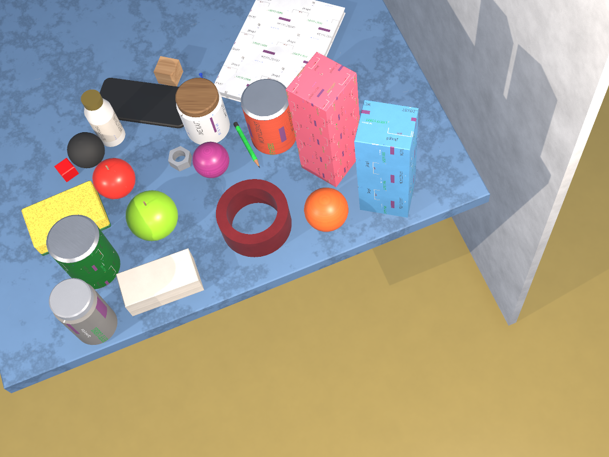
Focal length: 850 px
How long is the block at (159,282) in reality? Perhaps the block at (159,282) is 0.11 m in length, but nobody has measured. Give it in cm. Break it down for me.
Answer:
Depth: about 122.7 cm
Opposite edges: (121, 296), (197, 269)
Apparent size = sqrt((197 - 121)^2 + (296 - 269)^2) = 81 px
Real size = depth * apparent size / focal length = 122.7 * 81 / 850 = 11.7 cm
